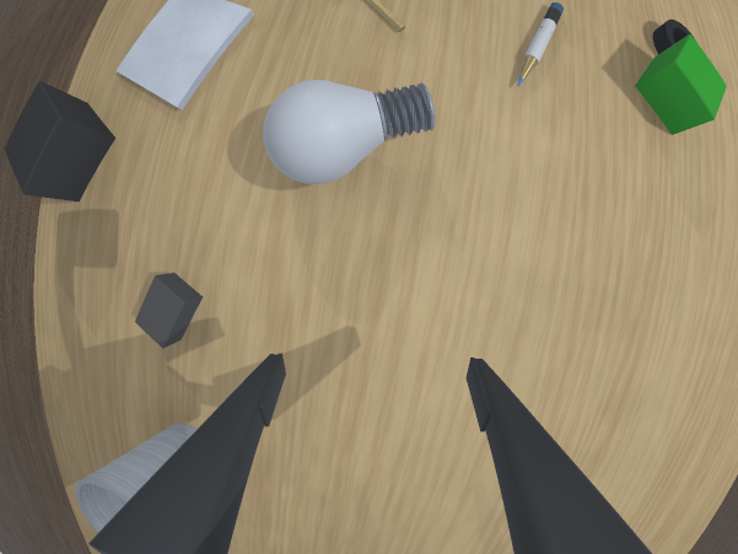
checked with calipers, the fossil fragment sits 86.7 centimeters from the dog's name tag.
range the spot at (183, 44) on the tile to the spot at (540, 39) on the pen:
24.1 centimeters
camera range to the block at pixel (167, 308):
17.4 centimeters
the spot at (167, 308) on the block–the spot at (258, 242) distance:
6.8 centimeters
